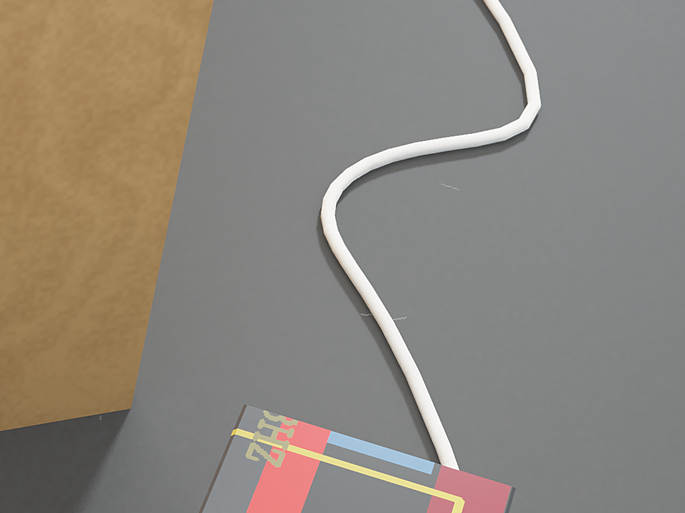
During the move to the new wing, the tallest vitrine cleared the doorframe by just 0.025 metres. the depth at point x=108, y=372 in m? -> Its depth is about 0.69 metres.
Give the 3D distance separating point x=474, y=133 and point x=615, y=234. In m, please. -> Around 0.06 metres.
